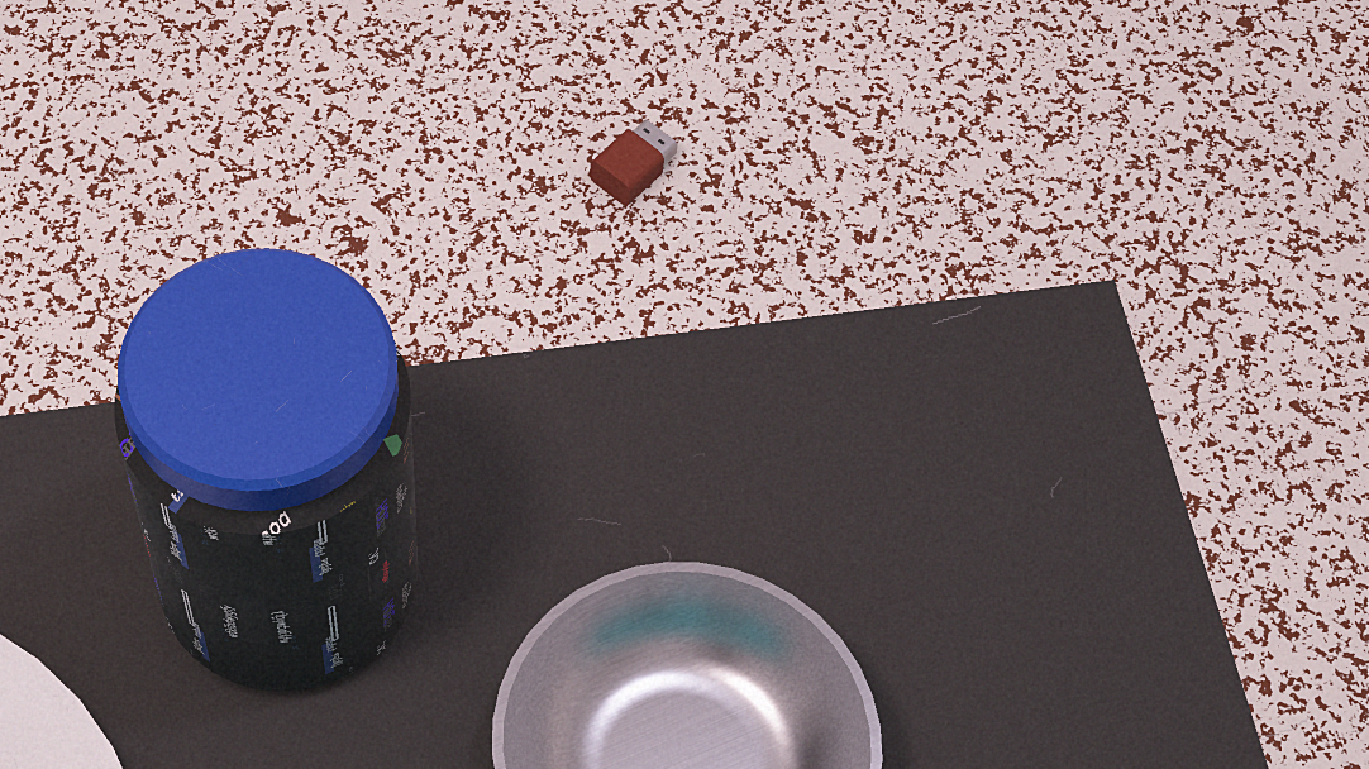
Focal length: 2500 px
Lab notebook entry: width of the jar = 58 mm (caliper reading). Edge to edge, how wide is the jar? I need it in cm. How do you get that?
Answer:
Real span = 5.8 cm (as stated)
So the width is 5.8 cm.
